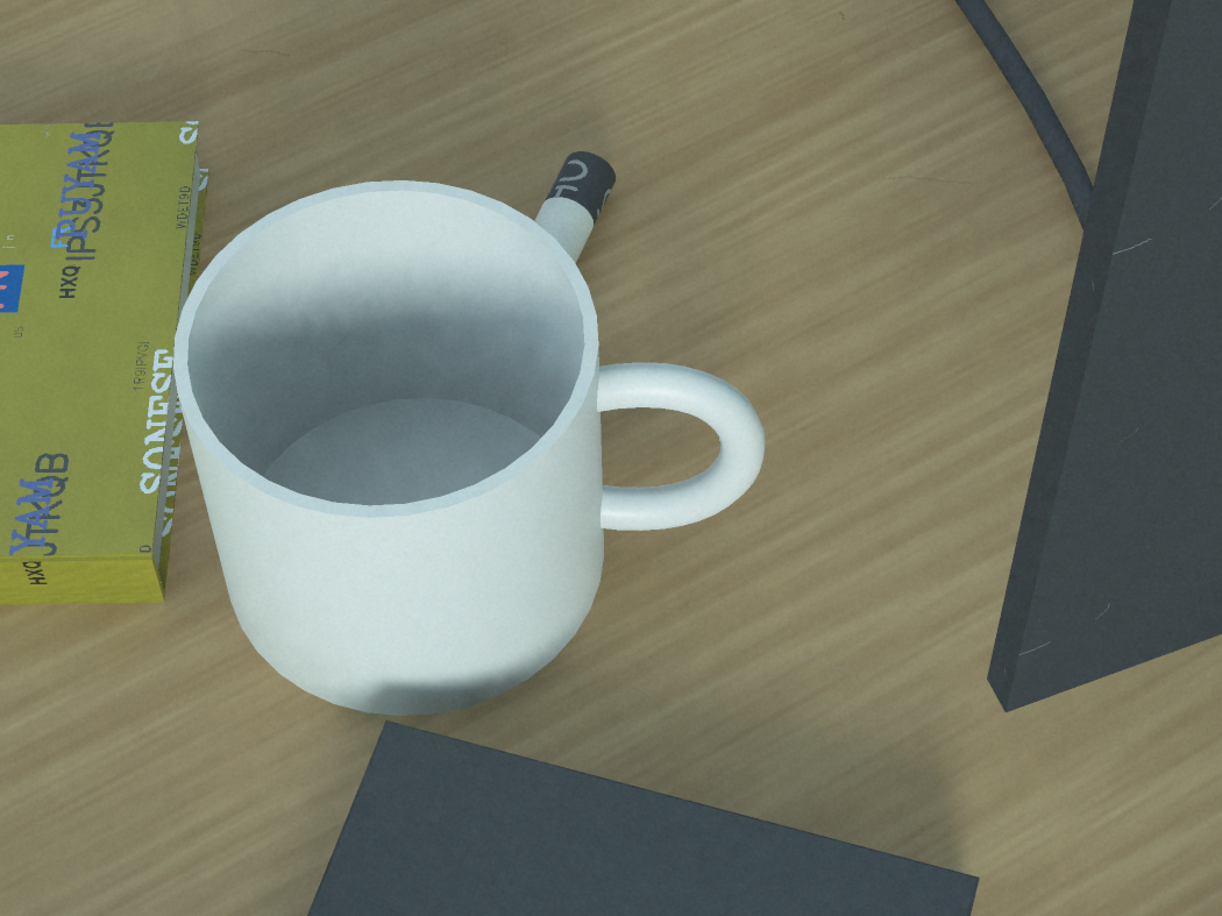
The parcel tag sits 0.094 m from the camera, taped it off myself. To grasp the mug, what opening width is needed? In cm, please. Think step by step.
Distance ≈ 56.1 cm
Opposite edges: (228, 591), (585, 282)
Apparent size = √((585 - 228)² + (591 - 282)²) = 472 px
Focal length ≈ 2540 px
Actual size = distance × apparent size / focal length = 56.1 × 472 / 2540 = 10.4 cm
